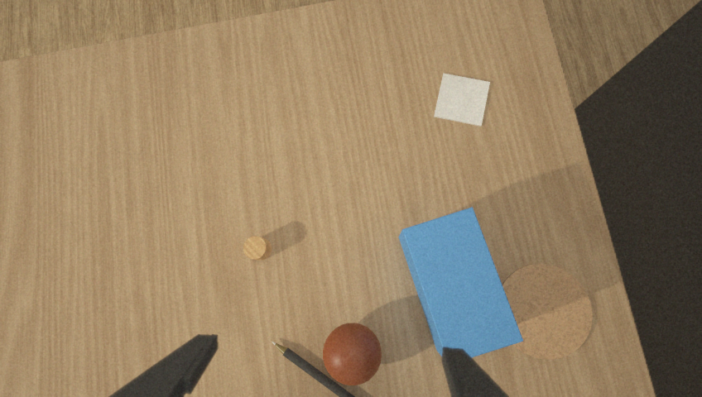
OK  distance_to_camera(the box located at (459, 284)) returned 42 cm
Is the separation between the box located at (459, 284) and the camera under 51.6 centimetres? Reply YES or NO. YES
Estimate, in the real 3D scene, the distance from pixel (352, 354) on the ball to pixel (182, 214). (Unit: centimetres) I get 28.4 centimetres.
